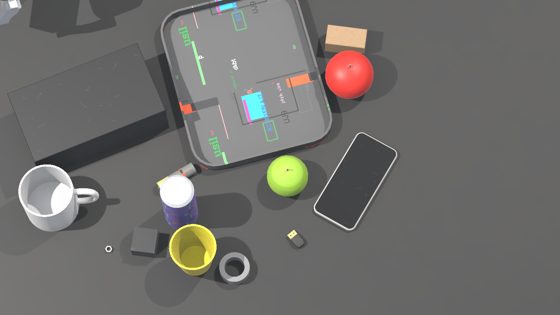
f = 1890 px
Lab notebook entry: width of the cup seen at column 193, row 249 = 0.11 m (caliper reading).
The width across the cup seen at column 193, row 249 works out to 0.11 m.
